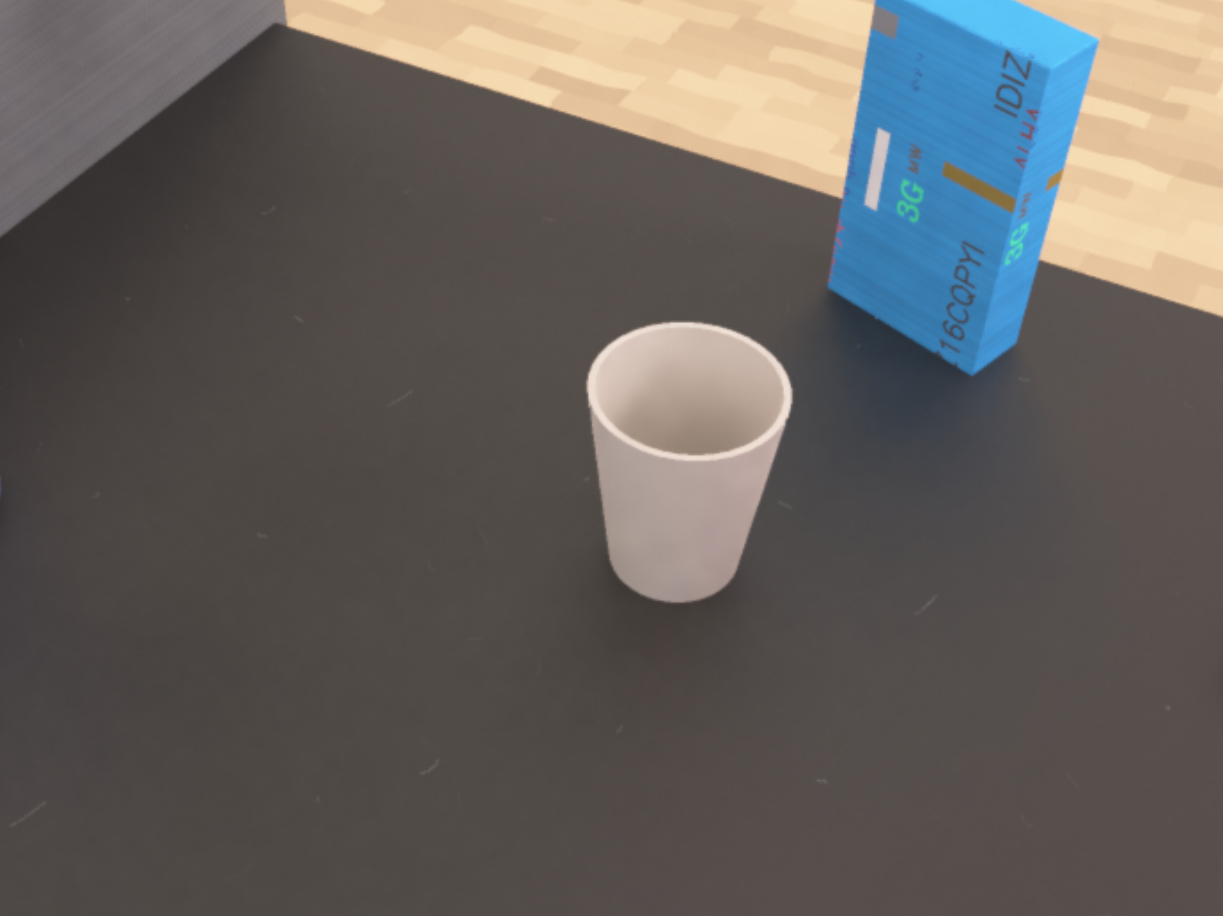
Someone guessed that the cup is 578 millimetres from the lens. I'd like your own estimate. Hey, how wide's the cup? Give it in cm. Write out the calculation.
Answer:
Distance: about 65.3 cm
Edge pixels: (594, 432), (762, 488)
Size in the image = sqrt((762 - 594)^2 + (488 - 432)^2) = 177 px
Focal length: about 1660 px
True size = distance * size in the image / focal length = 65.3 * 177 / 1660 = 7.0 cm
